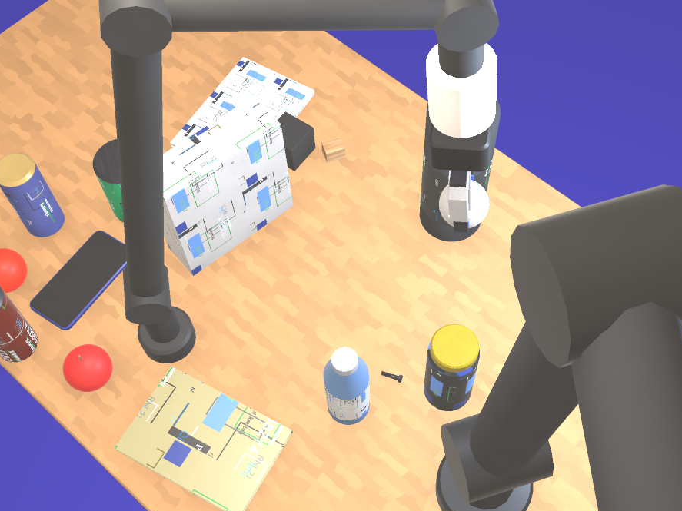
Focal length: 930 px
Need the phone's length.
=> approx. 14.3 cm
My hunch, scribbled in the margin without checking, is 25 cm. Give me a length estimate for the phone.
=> approx. 14.3 cm
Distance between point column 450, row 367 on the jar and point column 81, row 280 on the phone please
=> approx. 53.1 cm
